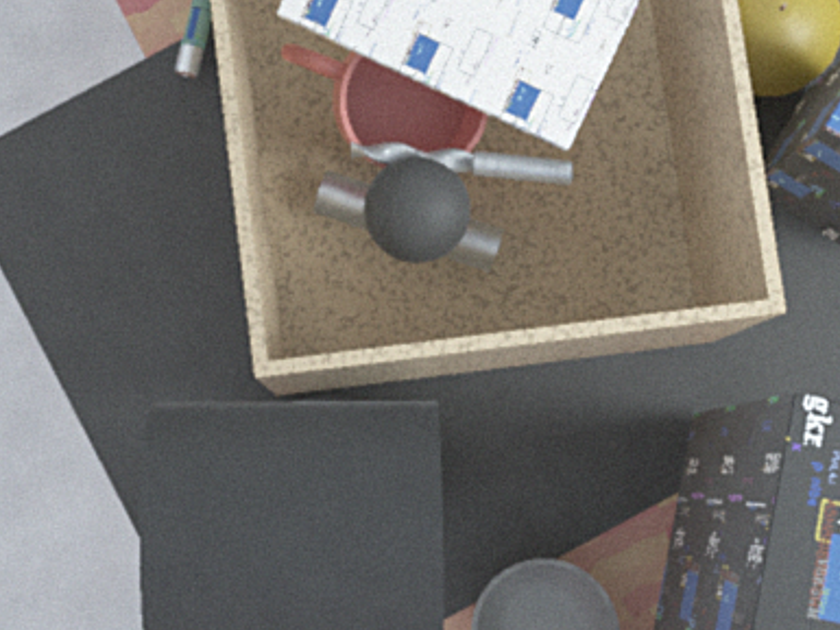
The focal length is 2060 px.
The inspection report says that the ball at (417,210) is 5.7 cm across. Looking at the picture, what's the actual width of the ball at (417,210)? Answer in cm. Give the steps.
Physical size = 5.7 cm (from the question)
There's nothing to calculate: the width is 5.7 cm.
